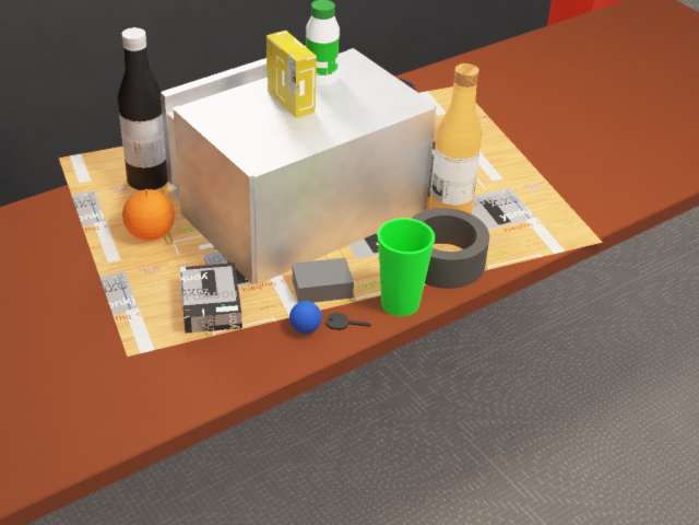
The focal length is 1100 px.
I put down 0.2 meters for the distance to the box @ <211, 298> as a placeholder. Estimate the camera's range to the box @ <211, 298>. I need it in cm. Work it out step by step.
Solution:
Actual size ≈ 6.9 cm
Edges: (182, 300), (238, 295)
Apparent size = sqrt((238 - 182)^2 + (300 - 295)^2) = 56 px
Distance = focal length * actual size / apparent size = 1100 * 6.9 / 56 = 135.5 cm
